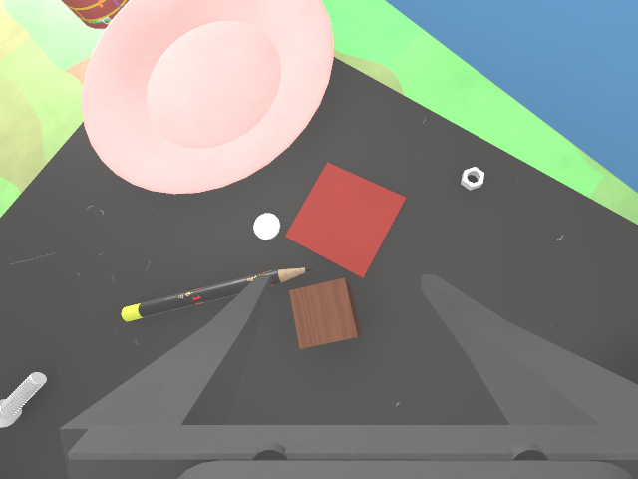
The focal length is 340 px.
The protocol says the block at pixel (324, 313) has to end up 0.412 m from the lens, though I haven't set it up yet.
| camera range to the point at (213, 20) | 0.305 m. |
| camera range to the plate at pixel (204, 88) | 0.29 m. |
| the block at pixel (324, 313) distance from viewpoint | 0.201 m. |
